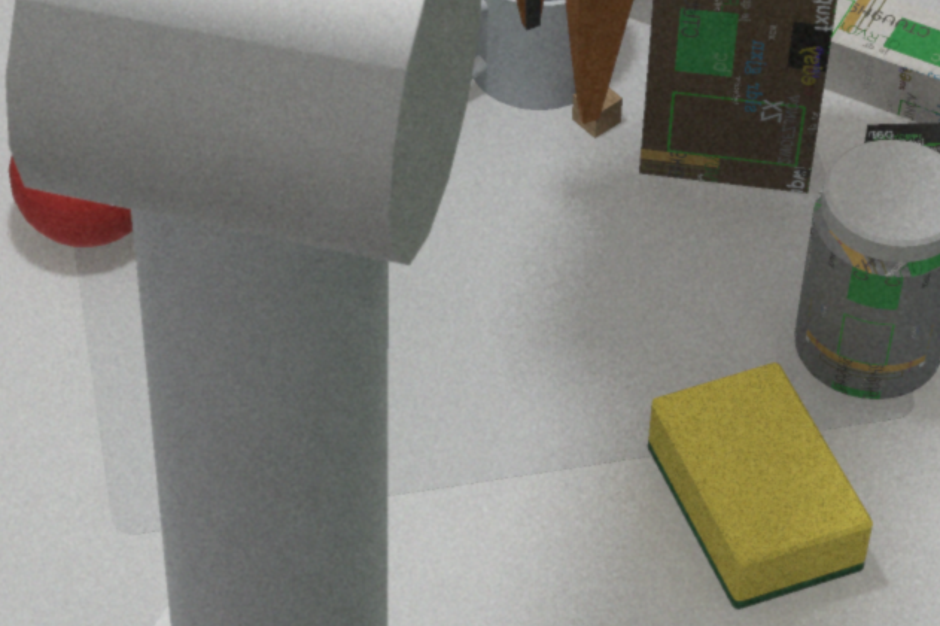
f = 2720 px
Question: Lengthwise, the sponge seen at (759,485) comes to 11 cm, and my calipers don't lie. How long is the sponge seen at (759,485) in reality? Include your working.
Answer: Real span ≈ 11.0 cm (from the question)
So the length is 11.0 cm.
